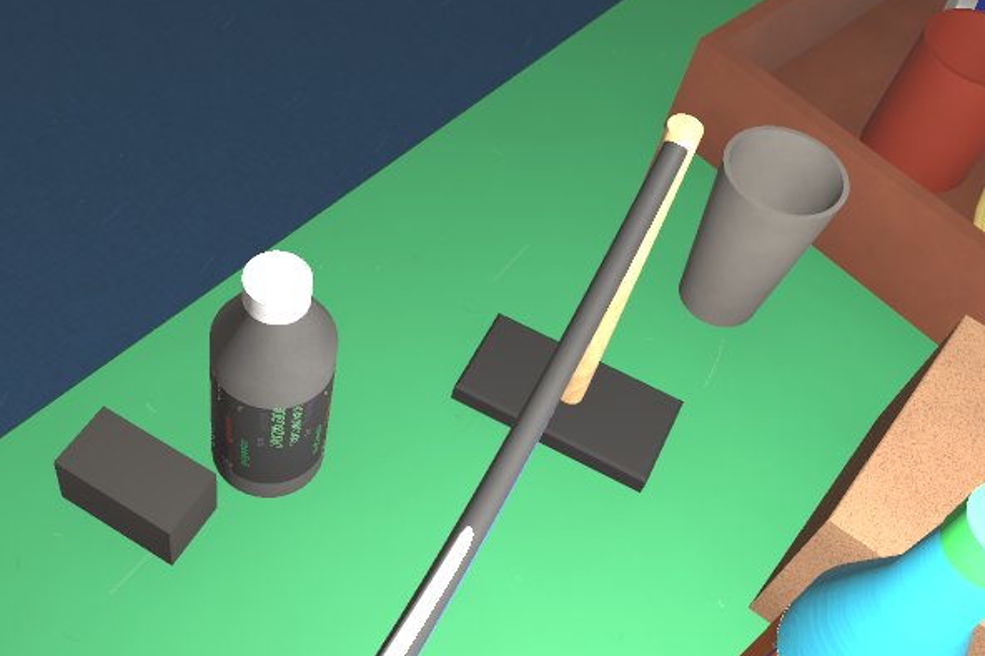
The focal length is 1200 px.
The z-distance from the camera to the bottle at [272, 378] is 52.6 cm.
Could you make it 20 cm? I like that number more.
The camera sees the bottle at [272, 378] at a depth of 52.6 cm.
